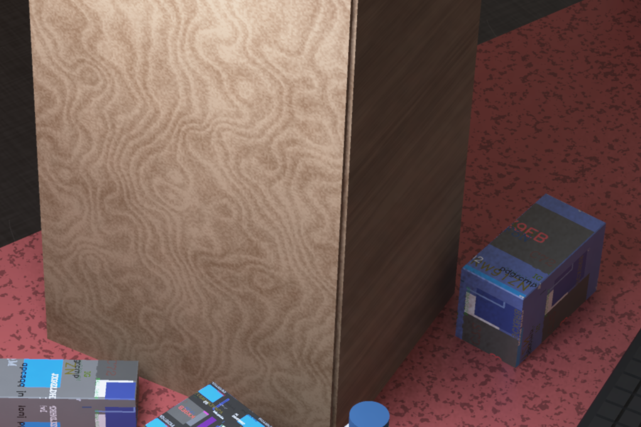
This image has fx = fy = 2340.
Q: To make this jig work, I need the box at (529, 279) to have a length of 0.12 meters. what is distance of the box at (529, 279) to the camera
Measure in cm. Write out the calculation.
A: True size ≈ 15.1 cm
Endpoints: (465, 340), (593, 217)
Size in pixels = sqrt((593 - 465)^2 + (340 - 217)^2) = 178 px
Depth = focal length * true size / size in pixels = 2340 * 15.1 / 178 = 198.5 cm
